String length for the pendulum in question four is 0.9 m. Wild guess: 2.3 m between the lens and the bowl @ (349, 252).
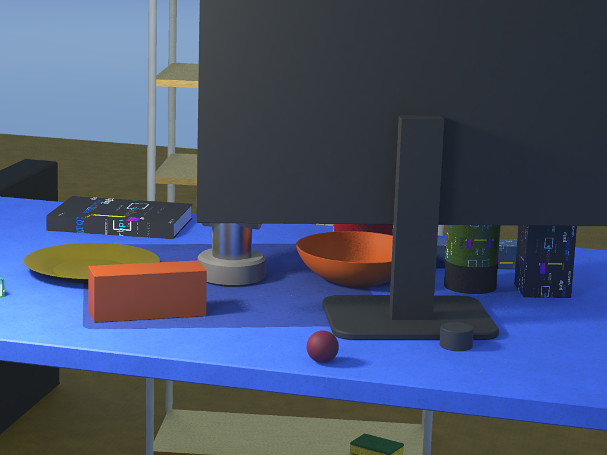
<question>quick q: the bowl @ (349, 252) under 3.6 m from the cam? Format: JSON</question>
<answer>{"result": true}</answer>
